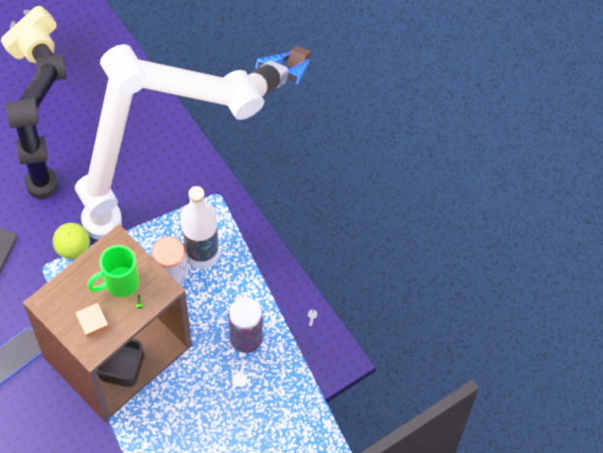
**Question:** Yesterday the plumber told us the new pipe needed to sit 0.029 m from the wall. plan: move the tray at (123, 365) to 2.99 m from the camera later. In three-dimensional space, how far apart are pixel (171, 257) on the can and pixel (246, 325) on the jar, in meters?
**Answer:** 0.24 m

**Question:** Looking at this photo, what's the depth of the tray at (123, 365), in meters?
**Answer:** 3.37 m

